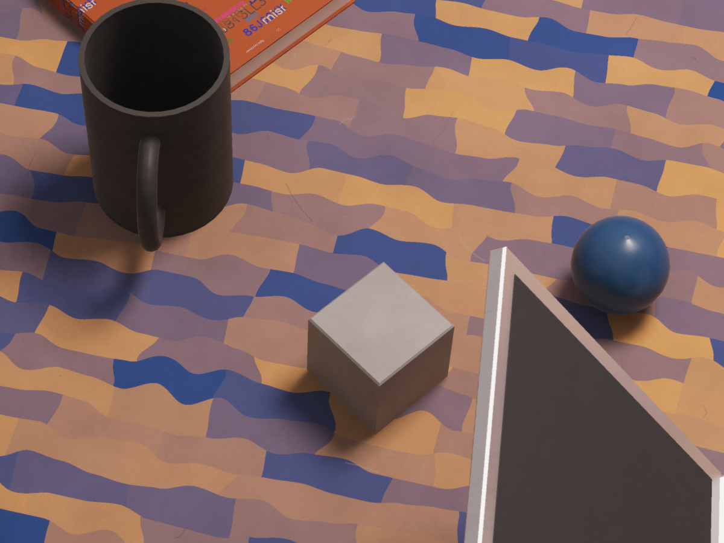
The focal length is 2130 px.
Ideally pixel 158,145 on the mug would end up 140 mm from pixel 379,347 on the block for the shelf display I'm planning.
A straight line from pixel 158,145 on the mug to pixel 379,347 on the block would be 146 mm long.
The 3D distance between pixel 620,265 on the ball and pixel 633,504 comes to 158 mm.
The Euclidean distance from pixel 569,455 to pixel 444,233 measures 247 mm.
